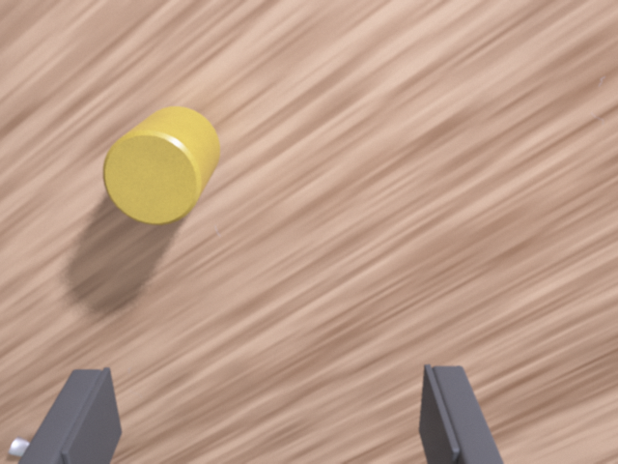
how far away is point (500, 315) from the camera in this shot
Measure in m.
0.268 metres
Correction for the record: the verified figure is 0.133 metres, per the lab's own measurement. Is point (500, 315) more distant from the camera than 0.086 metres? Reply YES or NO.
YES
